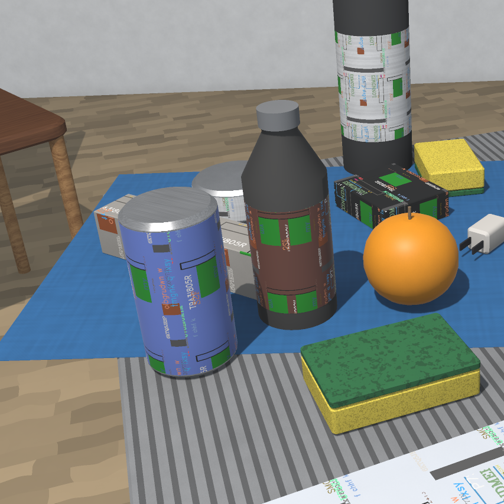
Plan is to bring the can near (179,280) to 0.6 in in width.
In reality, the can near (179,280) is 2.5 in wide.
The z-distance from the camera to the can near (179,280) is 22.2 in.
